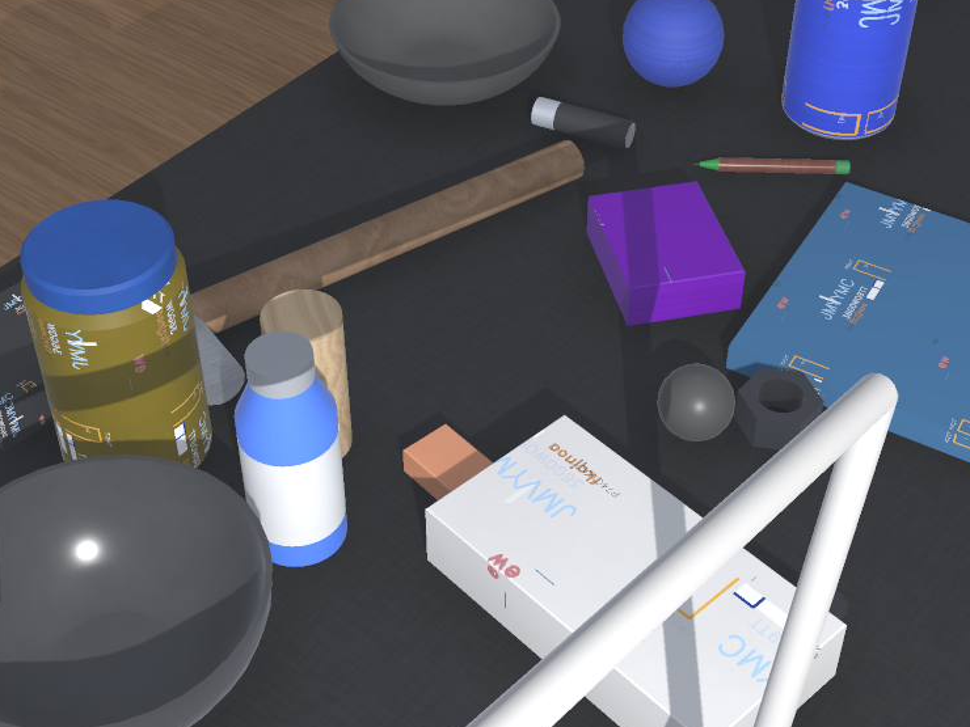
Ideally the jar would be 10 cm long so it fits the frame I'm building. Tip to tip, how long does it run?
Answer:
Around 12.1 cm.
